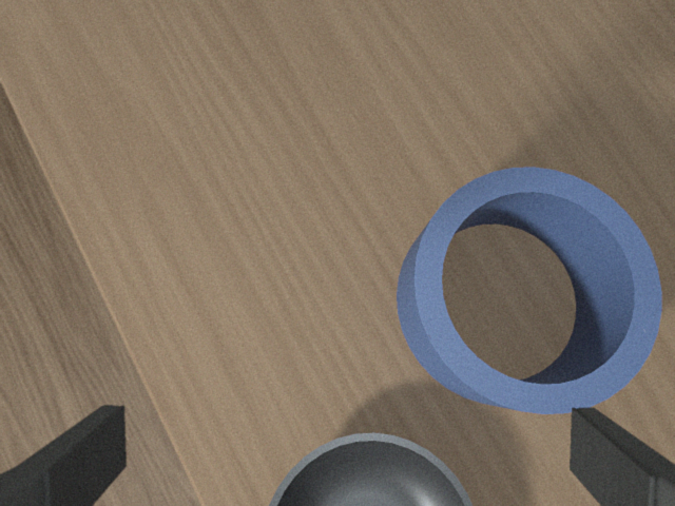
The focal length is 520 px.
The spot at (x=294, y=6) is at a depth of 282 mm.
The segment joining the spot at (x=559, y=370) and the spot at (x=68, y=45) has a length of 290 mm.
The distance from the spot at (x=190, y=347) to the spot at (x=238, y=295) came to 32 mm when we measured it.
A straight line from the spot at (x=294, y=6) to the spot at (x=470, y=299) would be 180 mm long.
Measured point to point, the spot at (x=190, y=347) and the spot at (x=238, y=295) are 32 mm apart.
